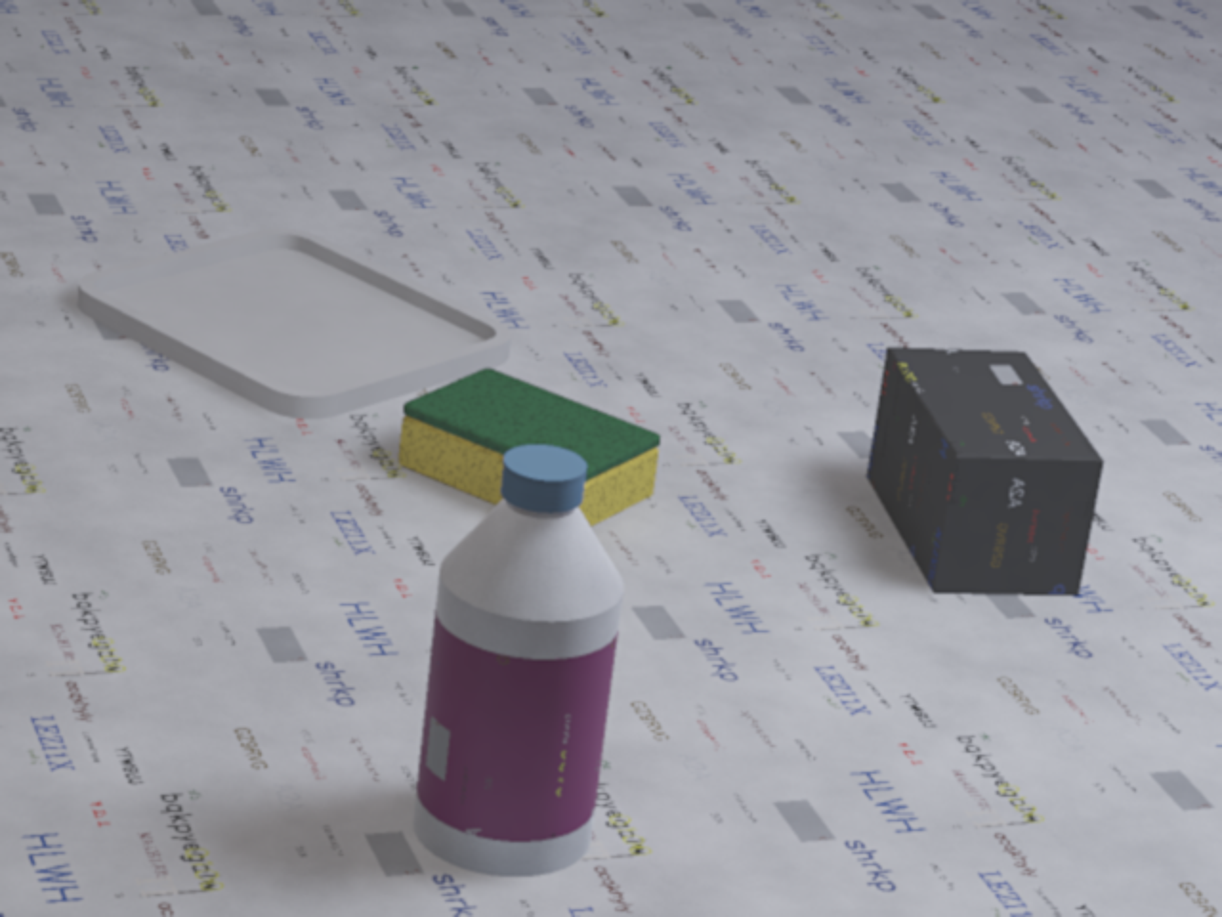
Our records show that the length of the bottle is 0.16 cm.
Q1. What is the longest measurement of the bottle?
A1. That 0.16 cm doesn't fit this picture. I'd estimate 0.16 m.

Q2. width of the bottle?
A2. About 0.07 m across.

